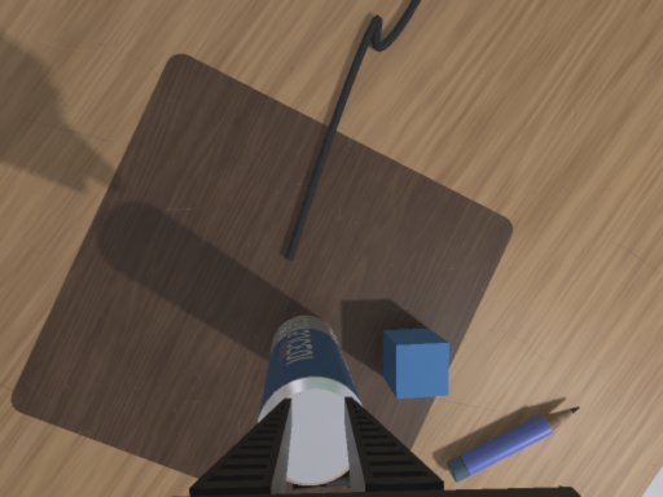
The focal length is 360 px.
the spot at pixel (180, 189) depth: 29 cm
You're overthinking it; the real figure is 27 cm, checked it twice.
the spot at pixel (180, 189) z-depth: 27 cm
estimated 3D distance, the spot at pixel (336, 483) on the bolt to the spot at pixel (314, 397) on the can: 17 cm
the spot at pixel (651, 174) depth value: 31 cm
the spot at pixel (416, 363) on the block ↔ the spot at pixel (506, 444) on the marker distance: 12 cm
